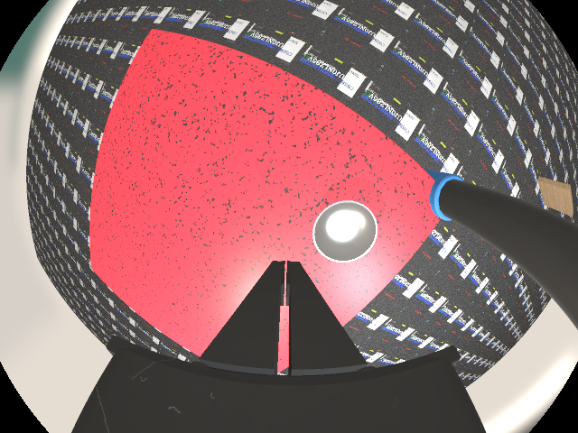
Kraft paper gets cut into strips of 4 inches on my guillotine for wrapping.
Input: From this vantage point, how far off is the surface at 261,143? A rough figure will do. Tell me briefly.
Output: Roughly 13 inches.
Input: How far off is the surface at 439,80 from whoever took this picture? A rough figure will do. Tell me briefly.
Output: Approximately 27 inches.
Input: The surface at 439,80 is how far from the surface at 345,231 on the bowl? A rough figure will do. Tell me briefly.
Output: 43 inches or so.
